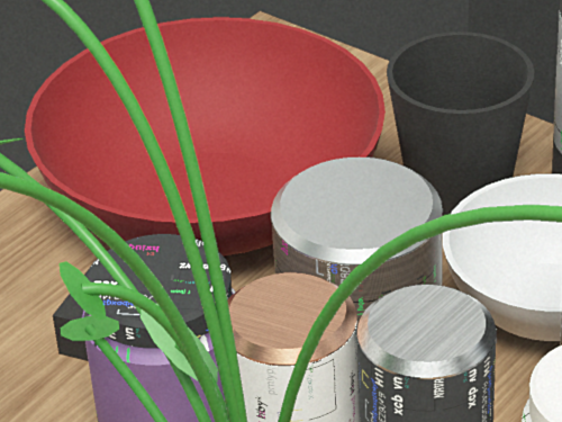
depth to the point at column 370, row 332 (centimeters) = 71.8
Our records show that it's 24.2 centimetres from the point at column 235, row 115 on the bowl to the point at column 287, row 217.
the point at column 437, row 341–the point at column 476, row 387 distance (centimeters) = 2.3
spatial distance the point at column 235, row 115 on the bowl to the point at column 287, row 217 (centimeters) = 24.2
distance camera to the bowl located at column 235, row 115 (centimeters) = 105
